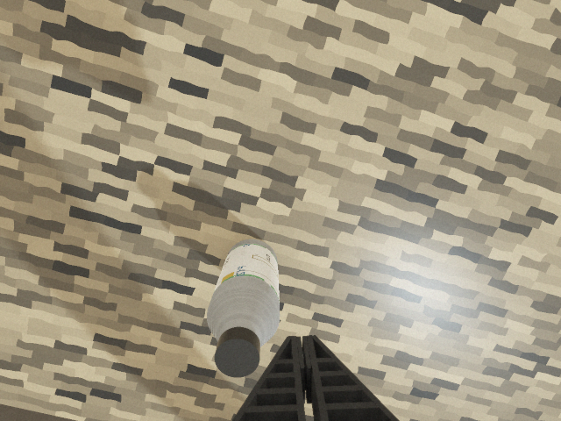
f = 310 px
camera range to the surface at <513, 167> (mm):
340
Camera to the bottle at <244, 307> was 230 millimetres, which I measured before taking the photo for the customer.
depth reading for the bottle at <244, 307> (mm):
230
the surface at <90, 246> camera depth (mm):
346
